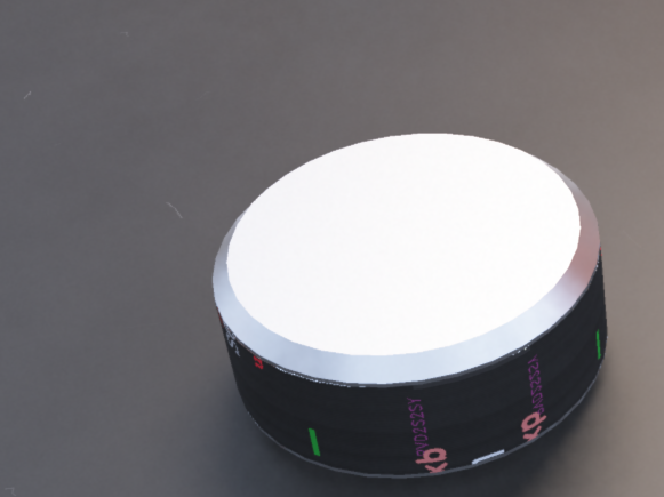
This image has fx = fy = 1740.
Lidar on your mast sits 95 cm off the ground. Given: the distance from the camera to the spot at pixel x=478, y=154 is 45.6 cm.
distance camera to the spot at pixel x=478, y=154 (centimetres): 45.6
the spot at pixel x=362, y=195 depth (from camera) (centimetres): 45
